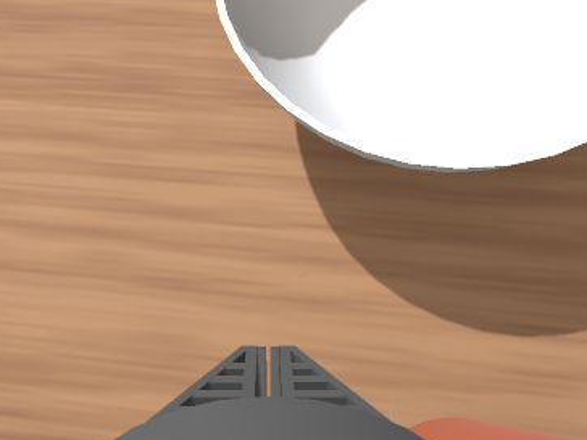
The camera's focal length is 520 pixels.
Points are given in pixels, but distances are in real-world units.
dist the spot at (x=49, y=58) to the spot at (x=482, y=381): 25.5 centimetres
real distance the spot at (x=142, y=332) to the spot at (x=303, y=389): 13.6 centimetres
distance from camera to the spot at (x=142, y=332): 21.8 centimetres
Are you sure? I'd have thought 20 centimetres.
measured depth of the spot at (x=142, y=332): 21.8 centimetres
